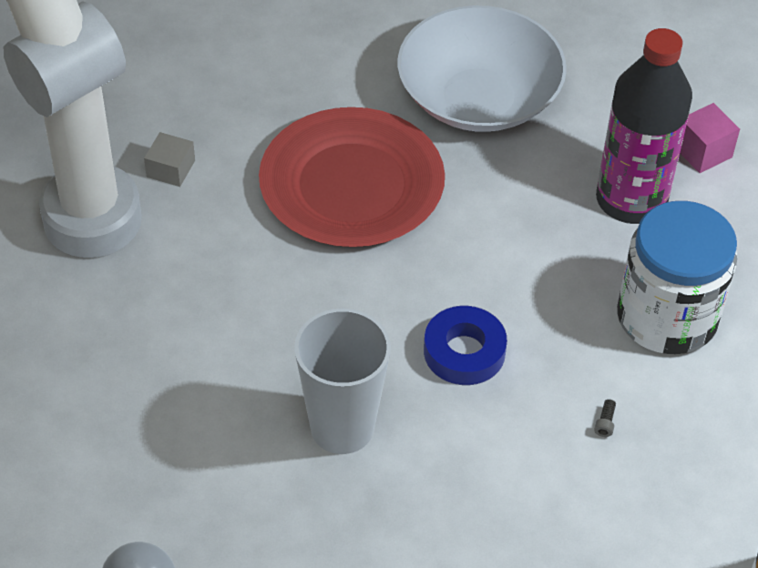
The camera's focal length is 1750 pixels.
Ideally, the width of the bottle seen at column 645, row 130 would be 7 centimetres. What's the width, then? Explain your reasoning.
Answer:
Depth ≈ 145.5 cm
Edge pixels: (609, 118), (683, 133)
Size in the image = √((683 - 609)² + (133 - 118)²) = 76 px
True size = depth × size in the image / focal length = 145.5 × 76 / 1750 = 6.3 cm
